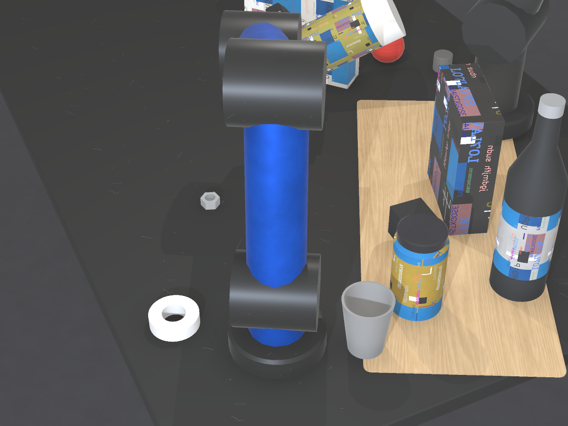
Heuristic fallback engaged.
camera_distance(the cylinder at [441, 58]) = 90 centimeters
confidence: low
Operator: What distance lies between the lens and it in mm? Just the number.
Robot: 1772
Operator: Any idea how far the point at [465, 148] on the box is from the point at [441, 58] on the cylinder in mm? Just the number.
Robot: 470
